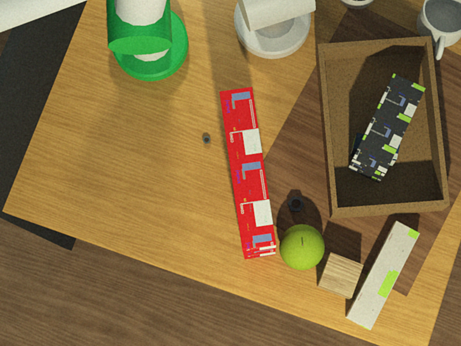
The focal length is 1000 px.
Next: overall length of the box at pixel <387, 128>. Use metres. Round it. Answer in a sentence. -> The overall length of the box at pixel <387, 128> works out to 0.2 metres.
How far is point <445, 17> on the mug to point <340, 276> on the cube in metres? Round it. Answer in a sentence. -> Measured in 3D, the distance from point <445, 17> on the mug to point <340, 276> on the cube is 0.5 metres.
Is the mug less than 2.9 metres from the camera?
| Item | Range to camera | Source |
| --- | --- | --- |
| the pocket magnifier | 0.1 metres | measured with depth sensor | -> Yes
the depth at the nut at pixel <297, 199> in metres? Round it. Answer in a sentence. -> The camera sees the nut at pixel <297, 199> at a depth of 1.8 metres.
